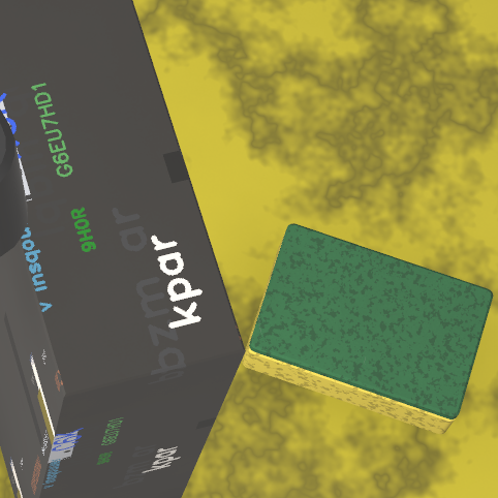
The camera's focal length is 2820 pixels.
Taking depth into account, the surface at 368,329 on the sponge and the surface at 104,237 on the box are 23 centimeters apart.
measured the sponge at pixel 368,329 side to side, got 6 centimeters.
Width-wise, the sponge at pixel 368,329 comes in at 6 centimeters.
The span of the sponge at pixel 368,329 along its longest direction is 8.6 centimeters.
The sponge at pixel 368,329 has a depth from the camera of 111.5 centimeters.
